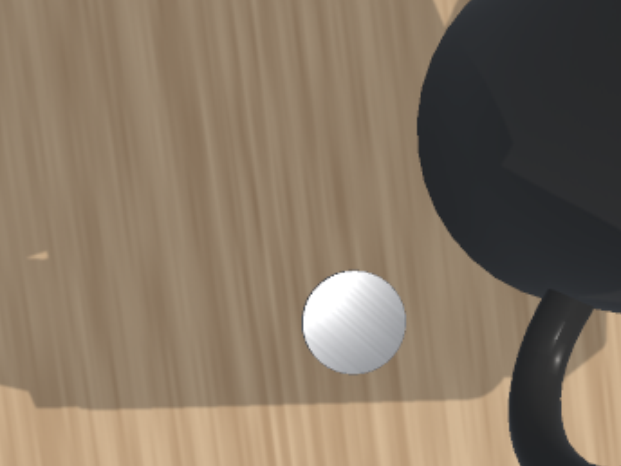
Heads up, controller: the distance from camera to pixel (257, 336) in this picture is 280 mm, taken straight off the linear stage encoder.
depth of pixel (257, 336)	280 mm
